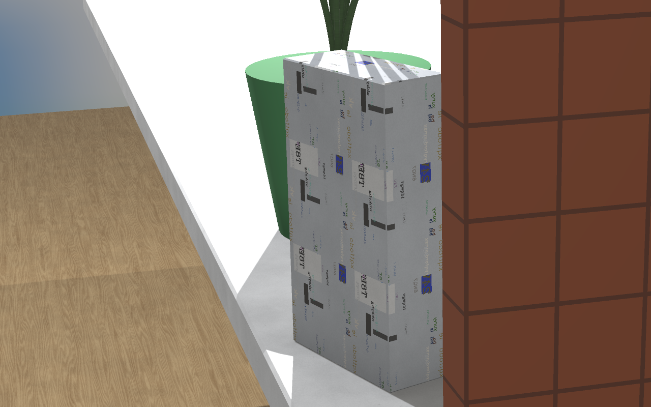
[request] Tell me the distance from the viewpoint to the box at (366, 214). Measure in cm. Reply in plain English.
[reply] It's about 75.2 cm away.
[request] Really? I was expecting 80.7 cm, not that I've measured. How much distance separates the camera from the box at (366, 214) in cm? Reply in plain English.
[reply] Estimated at 75.2 cm.
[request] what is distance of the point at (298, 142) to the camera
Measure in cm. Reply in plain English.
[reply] Roughly 79.6 cm.
